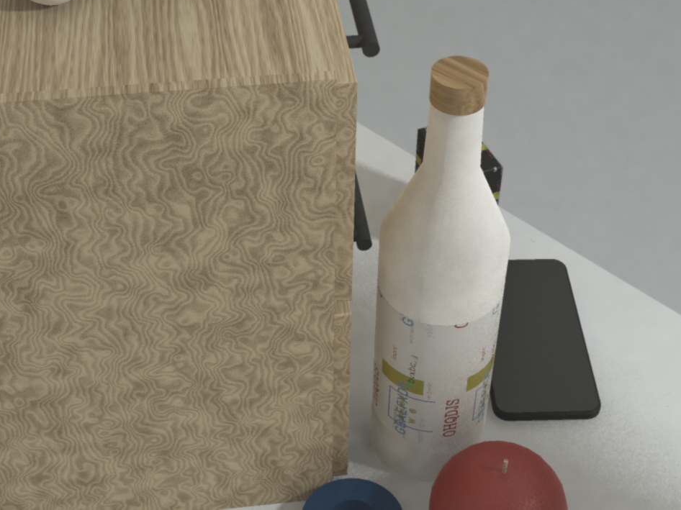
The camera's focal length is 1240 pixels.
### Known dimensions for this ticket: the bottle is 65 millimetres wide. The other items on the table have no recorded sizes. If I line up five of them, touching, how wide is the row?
325 millimetres

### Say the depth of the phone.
795 millimetres

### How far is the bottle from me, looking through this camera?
619 millimetres

